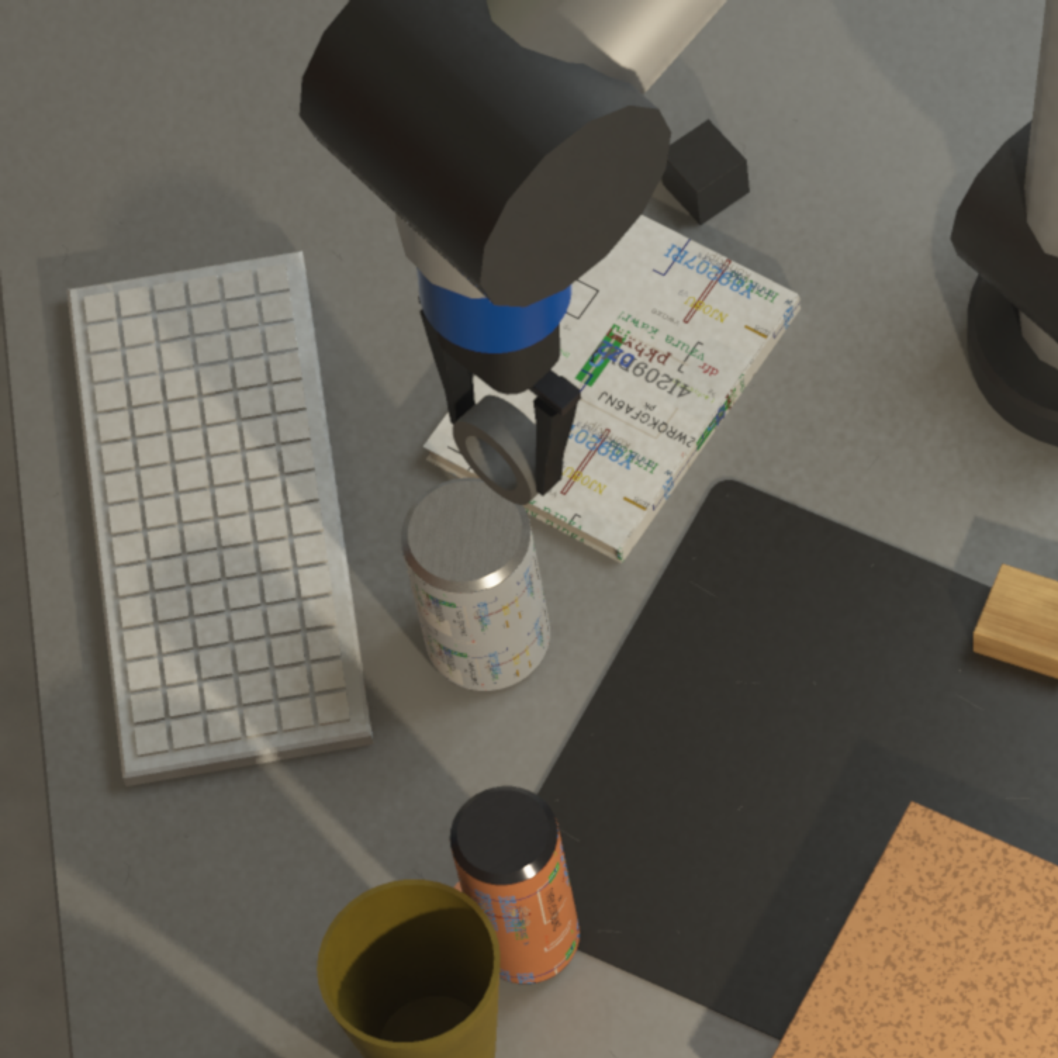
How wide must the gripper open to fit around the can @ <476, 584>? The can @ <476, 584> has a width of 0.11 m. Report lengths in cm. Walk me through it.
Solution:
True size = 11.0 cm, as given
There's nothing to calculate: the width is 11.0 cm.
